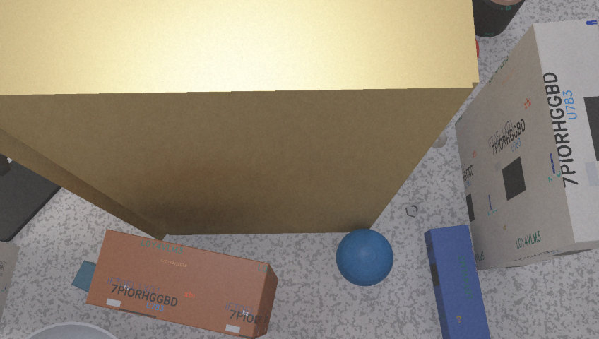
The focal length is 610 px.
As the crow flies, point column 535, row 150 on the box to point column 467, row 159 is 21 cm.
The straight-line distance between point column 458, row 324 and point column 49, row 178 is 48 cm.
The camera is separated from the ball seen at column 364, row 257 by 68 cm.
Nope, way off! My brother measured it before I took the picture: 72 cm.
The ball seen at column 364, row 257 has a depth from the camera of 72 cm.
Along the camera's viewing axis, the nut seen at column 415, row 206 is 80 cm out.
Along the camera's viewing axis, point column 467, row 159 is 78 cm out.
